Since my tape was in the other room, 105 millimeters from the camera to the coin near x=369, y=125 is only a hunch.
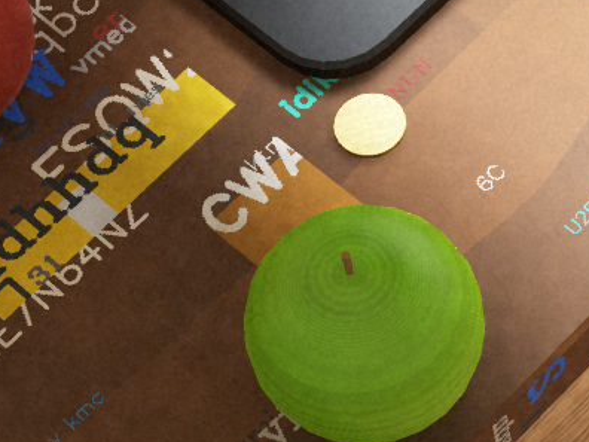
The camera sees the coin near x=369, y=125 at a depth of 860 millimeters.
